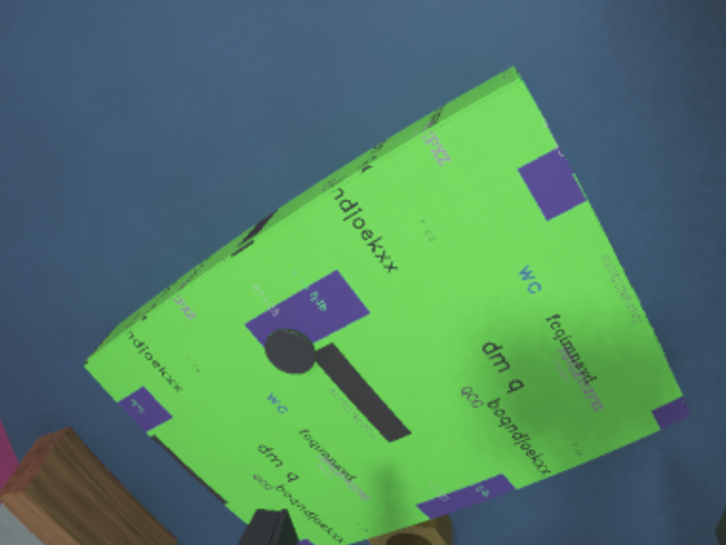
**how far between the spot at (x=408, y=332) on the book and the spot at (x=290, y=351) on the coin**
4.5 centimetres

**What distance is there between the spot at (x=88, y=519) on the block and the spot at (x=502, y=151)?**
30.7 centimetres

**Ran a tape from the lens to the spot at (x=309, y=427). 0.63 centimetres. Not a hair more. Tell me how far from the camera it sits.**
About 22.6 centimetres, going by the photo. Is 0.63 centimetres a typo?

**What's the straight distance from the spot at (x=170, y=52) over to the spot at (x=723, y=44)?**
19.8 centimetres

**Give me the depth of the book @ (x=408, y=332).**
19.4 centimetres

